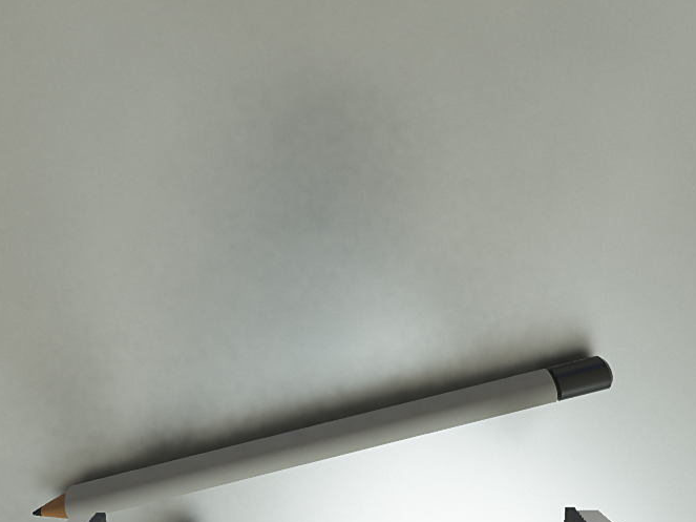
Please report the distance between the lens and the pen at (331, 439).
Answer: That's 12.2 centimeters.
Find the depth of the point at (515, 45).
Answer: Somewhere near 11.8 centimeters.
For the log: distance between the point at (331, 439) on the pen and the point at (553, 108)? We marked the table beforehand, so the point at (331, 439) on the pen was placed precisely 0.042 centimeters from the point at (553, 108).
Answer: 0.042 centimeters can't be right. It looks like about 9 centimeters.
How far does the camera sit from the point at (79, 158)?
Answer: 11.5 centimeters from the camera.
